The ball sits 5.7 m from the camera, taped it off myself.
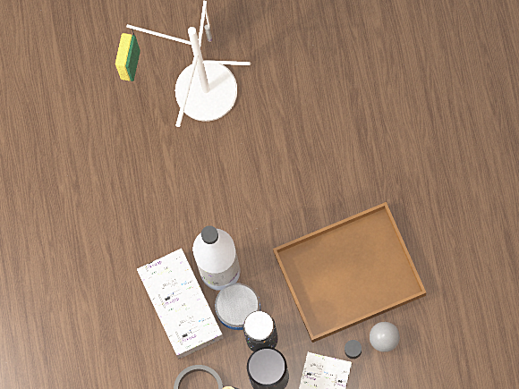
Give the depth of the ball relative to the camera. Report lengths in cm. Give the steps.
Distance from the camera = 570.0 cm (given)
So the depth is 570.0 cm.
